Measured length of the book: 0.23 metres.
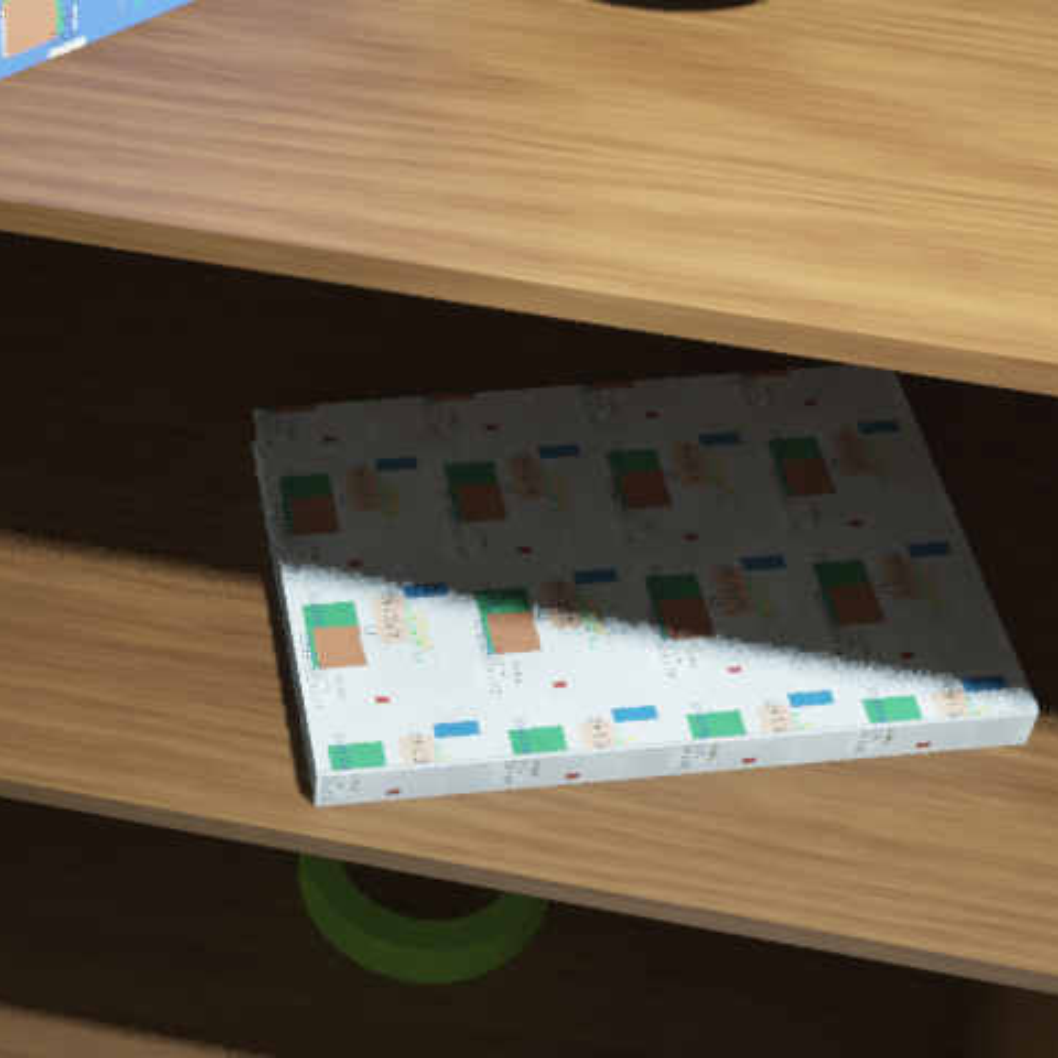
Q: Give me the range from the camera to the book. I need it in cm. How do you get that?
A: Physical span = 23.0 cm (your figure)
Endpoints: (280, 608), (969, 547)
Apparent span = √((969 - 280)² + (608 - 547)²) = 692 px
Focal length ≈ 2440 px
Depth = focal length · physical span / apparent span = 2440 · 23.0 / 692 = 81.1 cm
